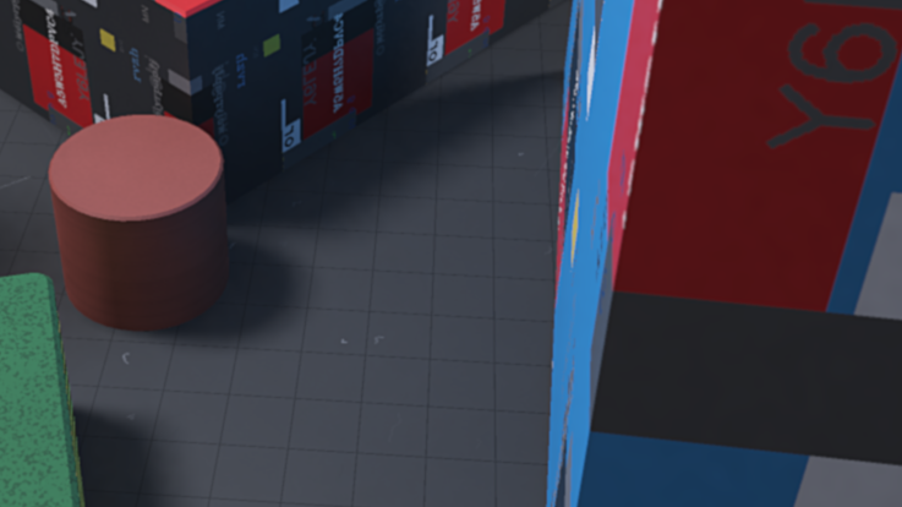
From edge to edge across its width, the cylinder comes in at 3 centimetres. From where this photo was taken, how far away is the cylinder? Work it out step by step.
Physical span = 3.0 cm, as given
Opposite edges: (57, 227), (225, 218)
Span in pixels = sqrt((225 - 57)^2 + (227 - 218)^2) = 168 px
Focal length ≈ 1450 px
Depth = focal length * physical span / span in pixels = 1450 * 3.0 / 168 = 25.9 cm
